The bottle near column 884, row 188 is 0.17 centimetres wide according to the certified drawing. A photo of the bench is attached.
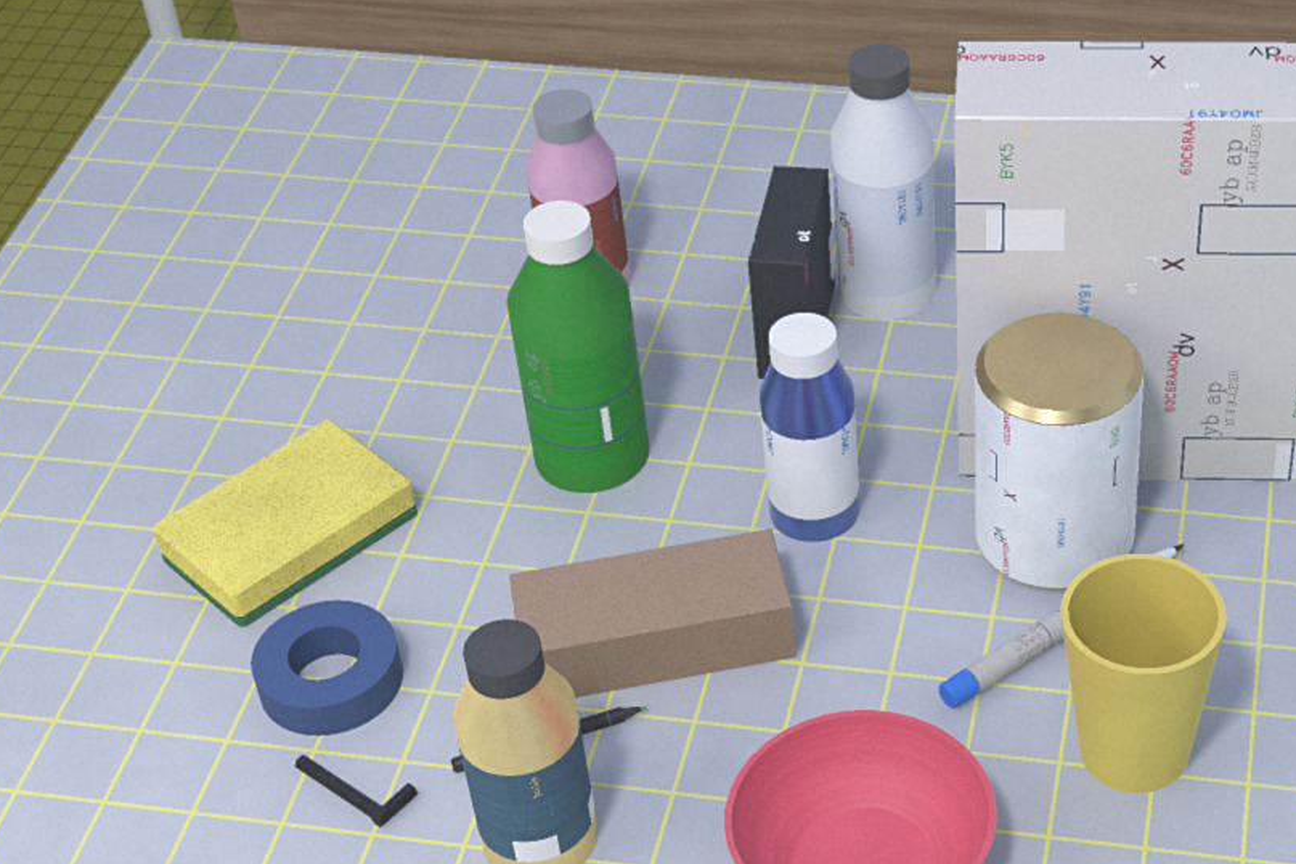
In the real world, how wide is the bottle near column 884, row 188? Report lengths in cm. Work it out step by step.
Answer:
0.17 centimetres can't be right, so I'll go by the picture.
Distance from the camera: about 120.0 cm
Endpoints: (833, 183), (931, 180)
Apparent size = sqrt((931 - 833)^2 + (183 - 180)^2) = 98 px
Focal length: about 2400 px
Actual size = distance from the camera * apparent size / focal length = 120.0 * 98 / 2400 = 4.9 cm
